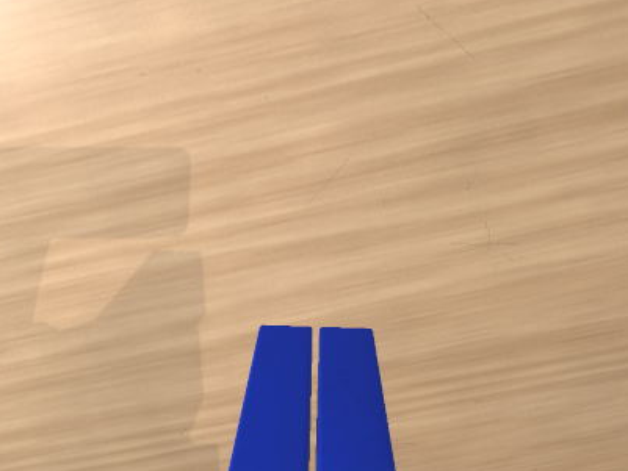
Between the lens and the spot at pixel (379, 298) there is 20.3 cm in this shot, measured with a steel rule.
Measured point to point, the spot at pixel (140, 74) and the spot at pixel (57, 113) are 2.4 cm apart.
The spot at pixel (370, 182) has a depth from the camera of 19 cm.
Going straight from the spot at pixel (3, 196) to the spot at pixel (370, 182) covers 9.6 cm.
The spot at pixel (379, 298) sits 20.3 cm from the camera.
